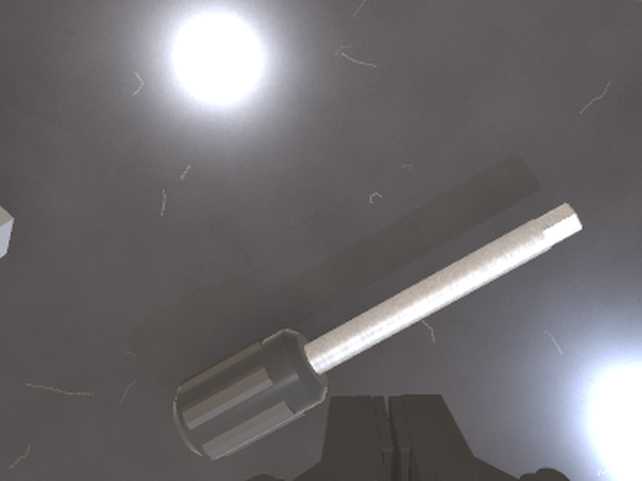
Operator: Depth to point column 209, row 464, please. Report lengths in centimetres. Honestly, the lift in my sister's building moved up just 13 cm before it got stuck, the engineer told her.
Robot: approximately 21cm
